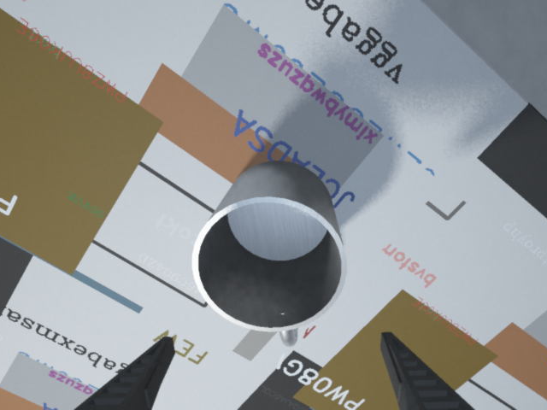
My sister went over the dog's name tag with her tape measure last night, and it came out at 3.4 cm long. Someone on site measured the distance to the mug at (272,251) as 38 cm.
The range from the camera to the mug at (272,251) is 38 cm.
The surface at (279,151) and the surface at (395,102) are 12.5 cm apart.
